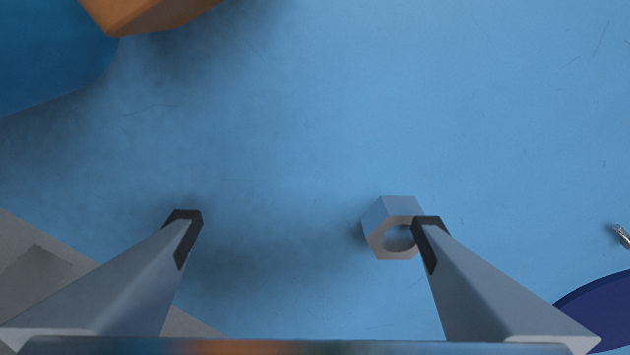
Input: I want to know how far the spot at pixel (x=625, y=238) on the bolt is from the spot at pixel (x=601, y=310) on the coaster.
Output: Measured point to point, the spot at pixel (x=625, y=238) on the bolt and the spot at pixel (x=601, y=310) on the coaster are 0.07 m apart.
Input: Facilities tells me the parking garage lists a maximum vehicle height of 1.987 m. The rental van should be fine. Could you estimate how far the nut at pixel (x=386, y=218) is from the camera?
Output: Relative to the camera, the nut at pixel (x=386, y=218) sits at a depth of 0.105 m.
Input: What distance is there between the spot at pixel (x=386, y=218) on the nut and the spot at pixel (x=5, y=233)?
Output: The vector from the spot at pixel (x=386, y=218) on the nut to the spot at pixel (x=5, y=233) has a length of 1.762 m.
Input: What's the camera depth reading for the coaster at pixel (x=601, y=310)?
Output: The distance from the camera to the coaster at pixel (x=601, y=310) is 0.166 m.
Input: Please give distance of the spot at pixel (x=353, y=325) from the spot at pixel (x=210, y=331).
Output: Measured in 3D, the distance from the spot at pixel (x=353, y=325) to the spot at pixel (x=210, y=331) is 1.851 m.
